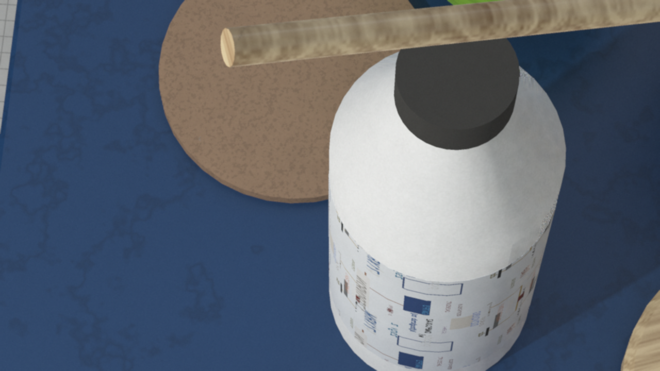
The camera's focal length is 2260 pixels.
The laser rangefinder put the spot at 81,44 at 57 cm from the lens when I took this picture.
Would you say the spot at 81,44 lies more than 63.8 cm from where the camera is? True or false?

false

